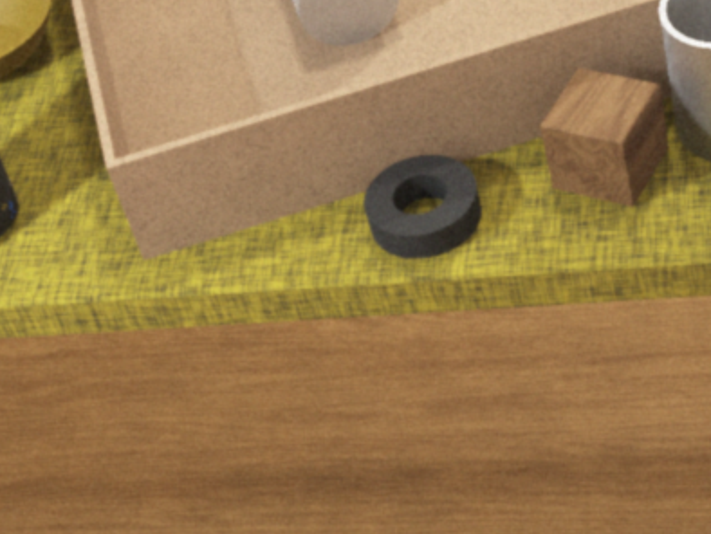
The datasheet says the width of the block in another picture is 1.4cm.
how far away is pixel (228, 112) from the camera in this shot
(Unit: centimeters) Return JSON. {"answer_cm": 135.2}
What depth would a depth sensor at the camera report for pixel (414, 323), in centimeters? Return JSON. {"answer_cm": 231.9}
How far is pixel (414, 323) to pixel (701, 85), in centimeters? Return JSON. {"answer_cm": 114.1}
